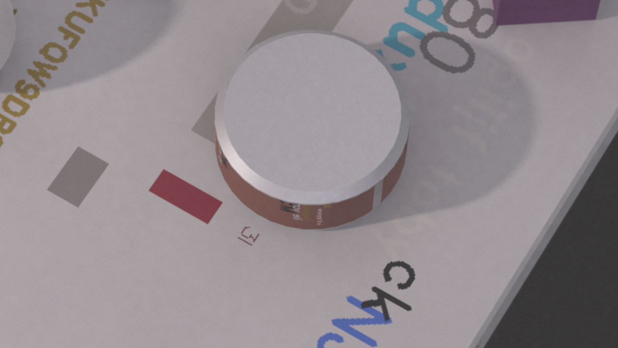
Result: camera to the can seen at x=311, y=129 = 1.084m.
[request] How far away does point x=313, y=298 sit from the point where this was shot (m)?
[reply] 1.088
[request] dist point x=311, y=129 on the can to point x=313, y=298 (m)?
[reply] 0.073
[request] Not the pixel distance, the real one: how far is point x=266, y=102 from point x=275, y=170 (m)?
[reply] 0.033
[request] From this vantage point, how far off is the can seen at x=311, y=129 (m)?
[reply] 1.084
